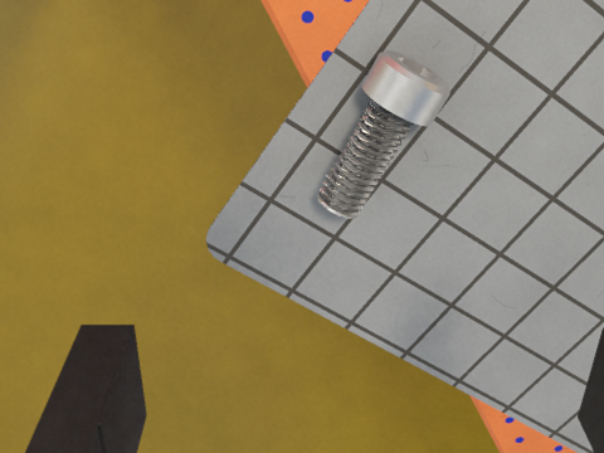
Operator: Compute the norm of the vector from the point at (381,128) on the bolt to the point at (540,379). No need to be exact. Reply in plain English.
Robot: About 0.14 meters, straight-line.
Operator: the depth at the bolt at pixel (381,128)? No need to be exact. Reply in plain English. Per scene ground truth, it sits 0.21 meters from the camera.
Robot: That's 0.21 meters.
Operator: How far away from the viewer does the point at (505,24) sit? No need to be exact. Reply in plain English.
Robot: 0.21 meters.
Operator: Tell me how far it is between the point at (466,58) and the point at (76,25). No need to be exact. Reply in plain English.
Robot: 0.76 meters
